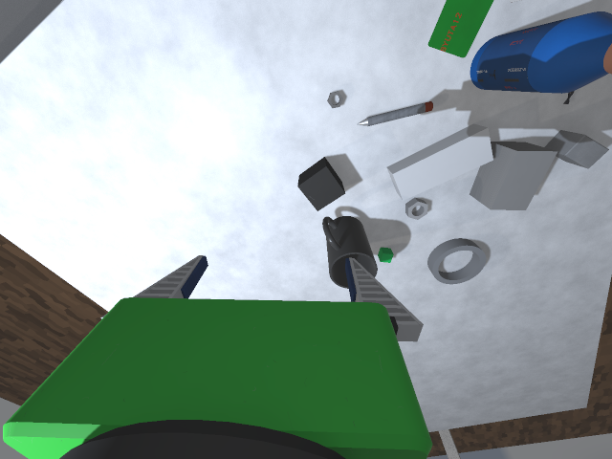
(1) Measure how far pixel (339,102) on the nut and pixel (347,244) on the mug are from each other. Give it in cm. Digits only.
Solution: 20.4
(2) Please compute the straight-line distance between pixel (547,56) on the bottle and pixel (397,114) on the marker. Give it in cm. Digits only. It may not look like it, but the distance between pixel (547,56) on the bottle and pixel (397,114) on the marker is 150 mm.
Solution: 15
